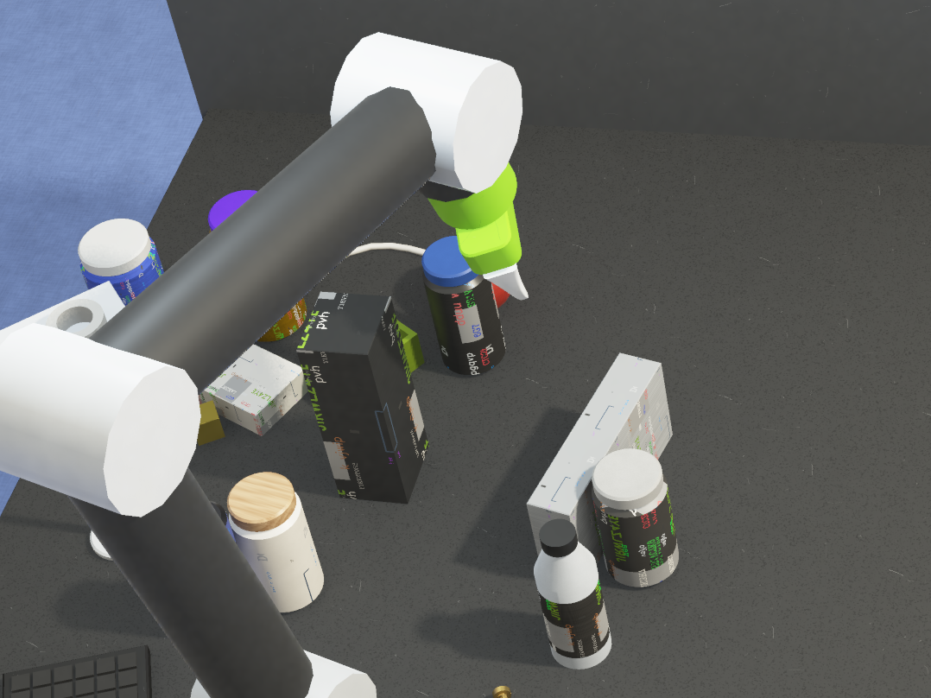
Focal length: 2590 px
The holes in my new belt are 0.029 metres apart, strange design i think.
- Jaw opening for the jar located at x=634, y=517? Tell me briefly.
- Something like 0.06 metres.
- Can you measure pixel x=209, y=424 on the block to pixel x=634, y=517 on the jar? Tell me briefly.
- Somewhere around 0.47 metres.
